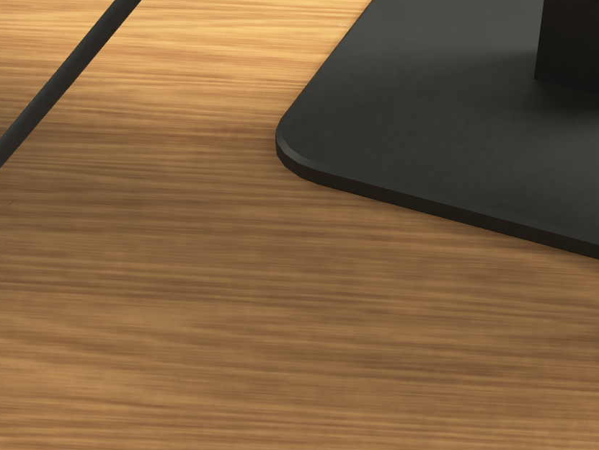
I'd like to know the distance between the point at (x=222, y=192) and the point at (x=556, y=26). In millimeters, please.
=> 148 mm.
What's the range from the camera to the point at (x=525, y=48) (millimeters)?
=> 685 mm.
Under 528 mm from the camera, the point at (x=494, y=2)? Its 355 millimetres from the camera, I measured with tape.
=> Yes.
